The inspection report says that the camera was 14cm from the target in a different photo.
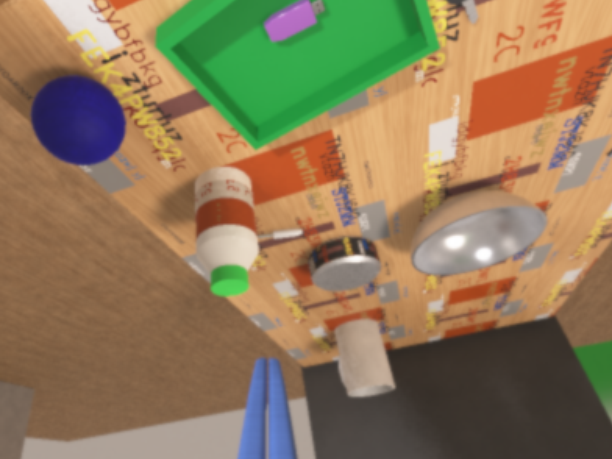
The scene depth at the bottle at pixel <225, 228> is 31cm.
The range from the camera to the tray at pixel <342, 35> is 27cm.
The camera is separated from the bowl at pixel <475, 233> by 50cm.
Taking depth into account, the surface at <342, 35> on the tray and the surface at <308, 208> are 19cm apart.
